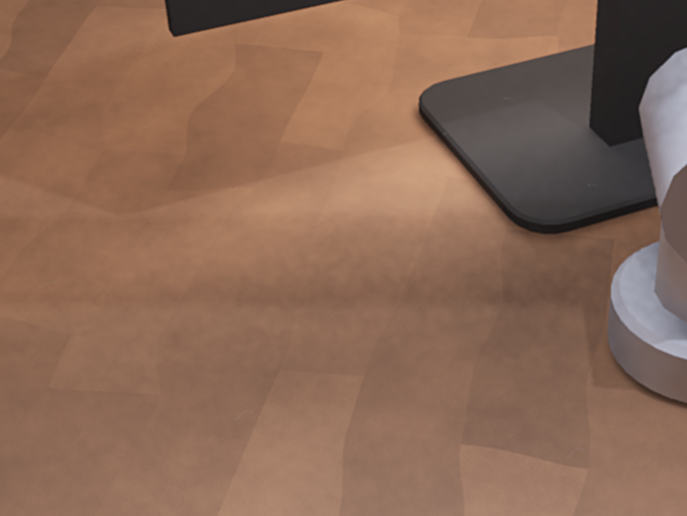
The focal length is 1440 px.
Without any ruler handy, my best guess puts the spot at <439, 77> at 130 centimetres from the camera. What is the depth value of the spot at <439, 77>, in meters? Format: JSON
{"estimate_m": 0.943}
